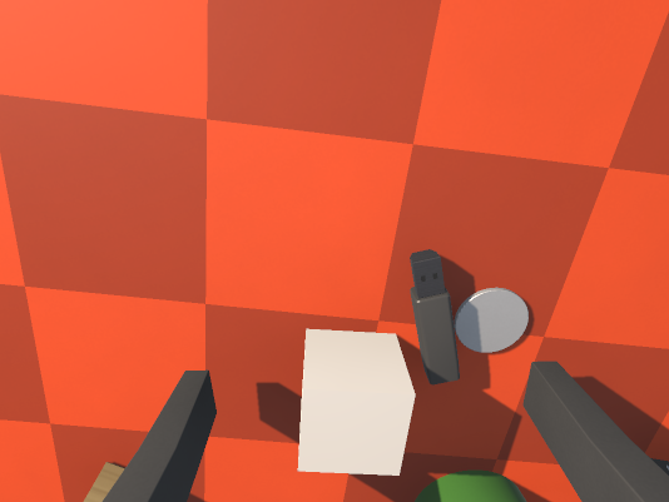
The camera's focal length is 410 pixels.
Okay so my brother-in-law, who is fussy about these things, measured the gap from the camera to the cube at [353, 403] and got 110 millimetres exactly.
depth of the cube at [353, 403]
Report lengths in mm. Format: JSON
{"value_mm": 110}

